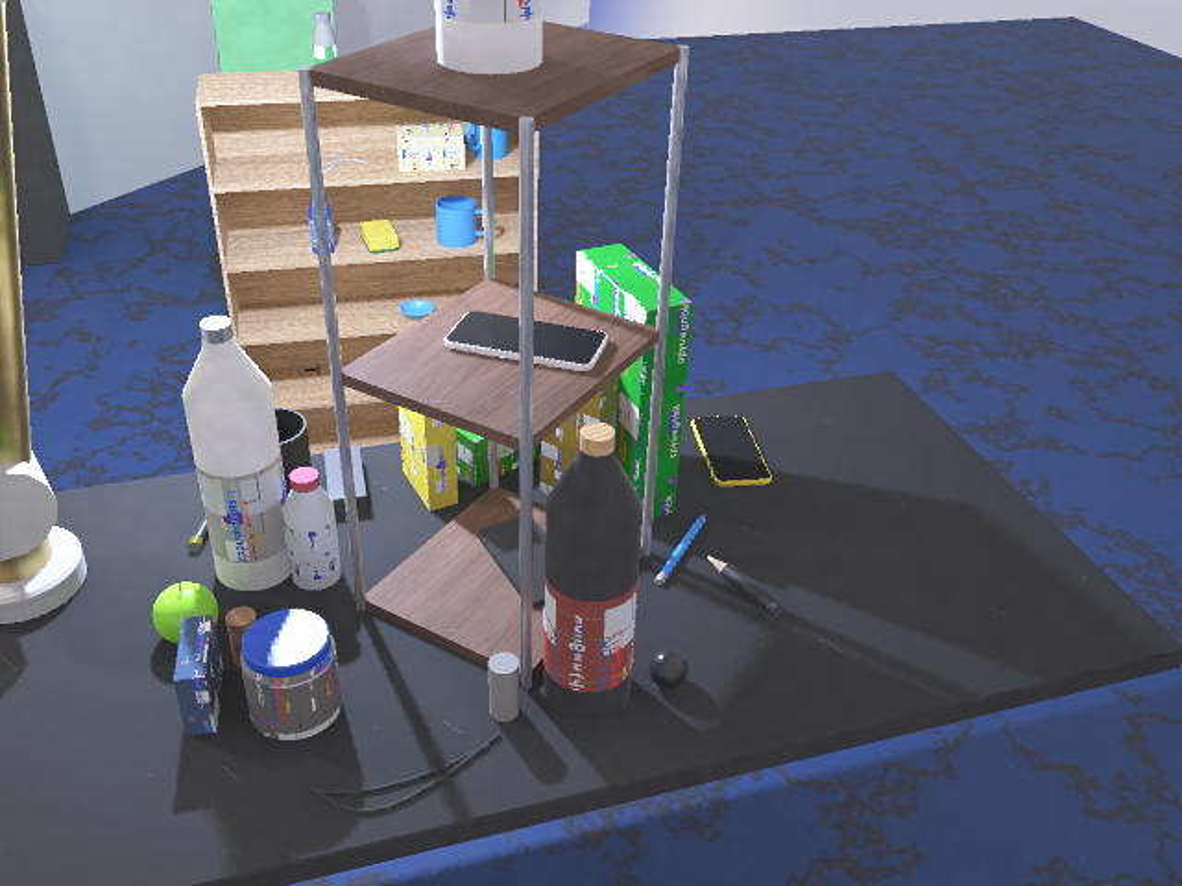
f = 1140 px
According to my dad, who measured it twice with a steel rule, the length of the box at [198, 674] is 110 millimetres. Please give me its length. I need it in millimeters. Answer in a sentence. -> The true length of the box at [198, 674], not its pixel size, is 110 millimetres.
